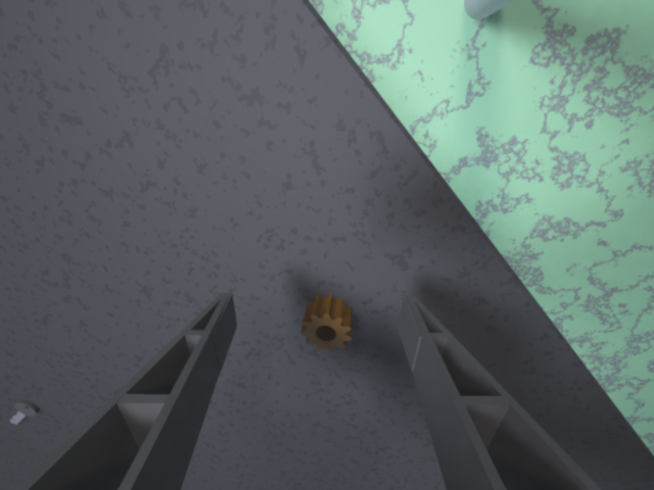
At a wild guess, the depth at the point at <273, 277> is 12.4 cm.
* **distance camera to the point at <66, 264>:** 18.8 cm
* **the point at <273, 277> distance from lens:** 17.2 cm
